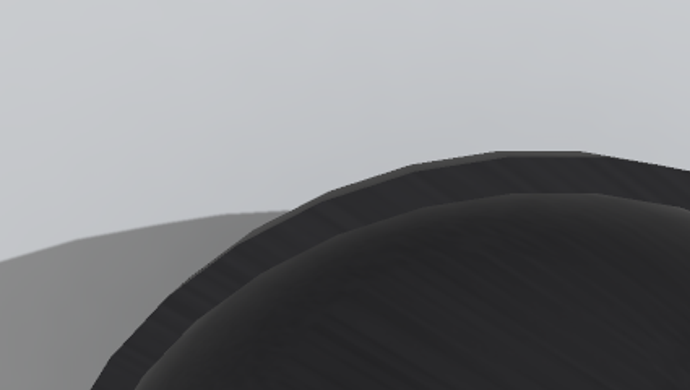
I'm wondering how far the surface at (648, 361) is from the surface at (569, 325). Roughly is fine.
I'd say 1 cm.
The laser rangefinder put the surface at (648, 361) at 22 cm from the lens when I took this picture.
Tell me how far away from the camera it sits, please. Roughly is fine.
Depth: 22 cm.
